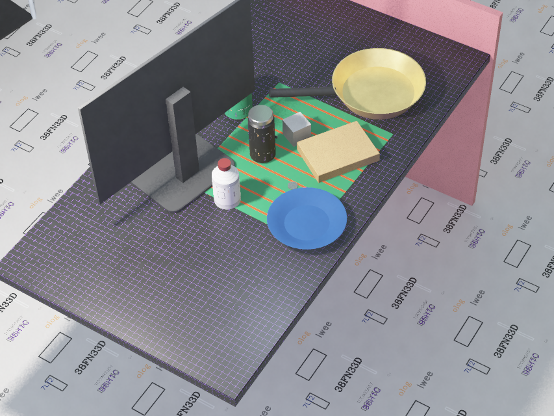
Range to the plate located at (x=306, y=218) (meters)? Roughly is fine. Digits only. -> 3
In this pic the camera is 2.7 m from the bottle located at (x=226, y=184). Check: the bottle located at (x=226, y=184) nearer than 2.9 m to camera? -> yes
